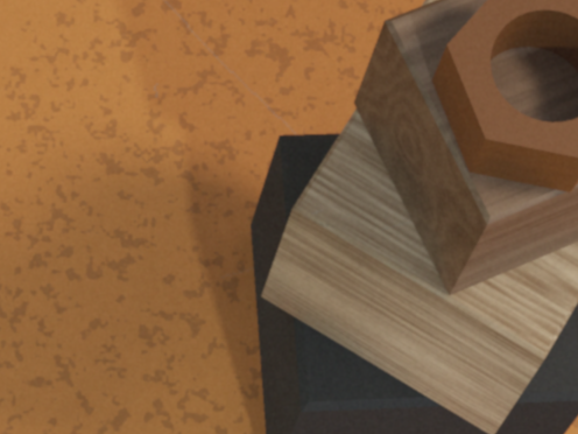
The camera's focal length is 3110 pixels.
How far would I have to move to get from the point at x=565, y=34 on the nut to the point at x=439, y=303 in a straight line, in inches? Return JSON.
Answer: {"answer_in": 2.1}
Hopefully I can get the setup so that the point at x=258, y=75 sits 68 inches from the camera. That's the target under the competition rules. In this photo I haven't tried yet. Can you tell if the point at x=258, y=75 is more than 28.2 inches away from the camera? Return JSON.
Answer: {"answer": false}
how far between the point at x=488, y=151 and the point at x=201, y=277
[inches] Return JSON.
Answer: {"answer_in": 5.6}
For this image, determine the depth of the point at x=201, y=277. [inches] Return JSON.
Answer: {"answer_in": 22.4}
